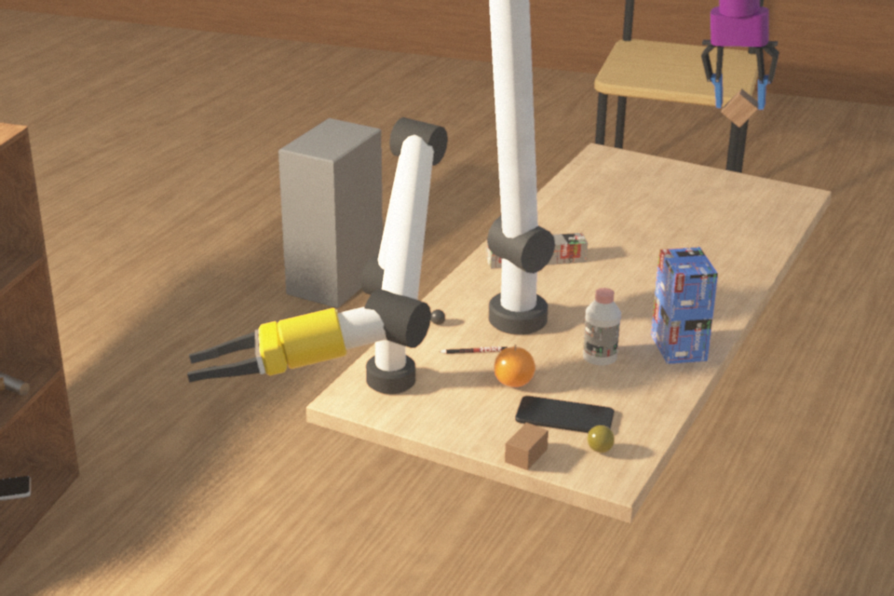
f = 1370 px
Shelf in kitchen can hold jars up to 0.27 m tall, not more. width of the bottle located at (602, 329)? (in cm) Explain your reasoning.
Depth ≈ 218.1 cm
Endpoints: (584, 325), (620, 327)
Apparent span = √((620 − 584)² + (327 − 325)²) = 36 px
True span = depth × apparent span / focal length = 218.1 × 36 / 1370 = 5.7 cm
